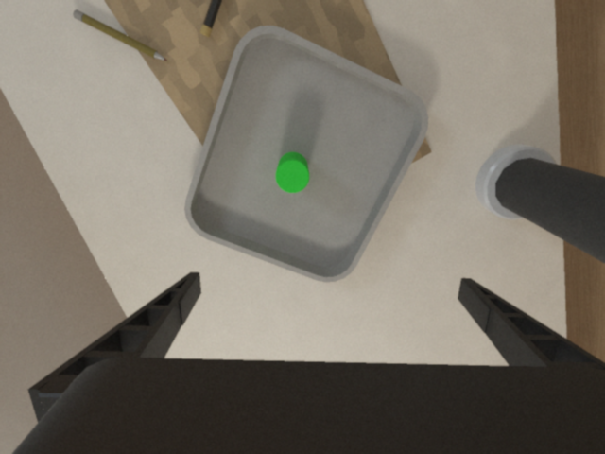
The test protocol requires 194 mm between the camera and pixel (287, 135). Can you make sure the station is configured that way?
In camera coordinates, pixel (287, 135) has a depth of 411 mm.
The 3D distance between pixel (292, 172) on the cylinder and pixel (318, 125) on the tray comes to 77 mm.
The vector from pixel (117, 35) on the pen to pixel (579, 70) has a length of 694 mm.
